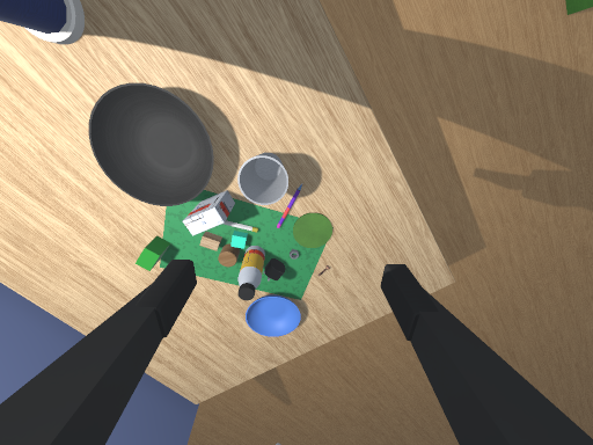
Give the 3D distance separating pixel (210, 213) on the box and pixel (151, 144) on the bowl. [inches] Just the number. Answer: 7
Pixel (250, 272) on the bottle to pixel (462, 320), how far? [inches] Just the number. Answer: 69.2
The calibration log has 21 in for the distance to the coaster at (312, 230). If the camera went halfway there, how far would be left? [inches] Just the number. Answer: 10.5
